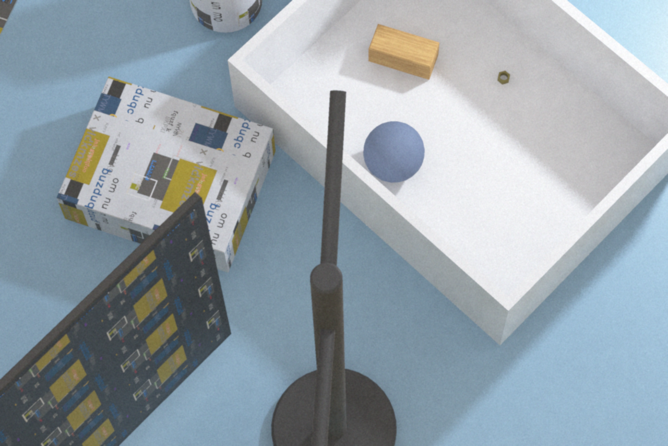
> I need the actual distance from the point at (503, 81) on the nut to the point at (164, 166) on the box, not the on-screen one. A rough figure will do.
0.4 m
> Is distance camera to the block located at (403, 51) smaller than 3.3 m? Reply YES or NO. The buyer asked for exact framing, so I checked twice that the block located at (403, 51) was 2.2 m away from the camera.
YES
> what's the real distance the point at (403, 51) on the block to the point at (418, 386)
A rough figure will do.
0.4 m
